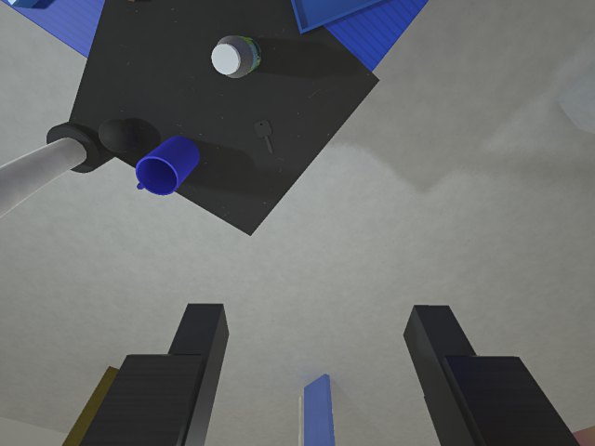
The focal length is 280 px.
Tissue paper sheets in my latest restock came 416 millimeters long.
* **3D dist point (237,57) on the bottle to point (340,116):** 227 millimeters
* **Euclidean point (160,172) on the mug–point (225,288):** 1508 millimeters
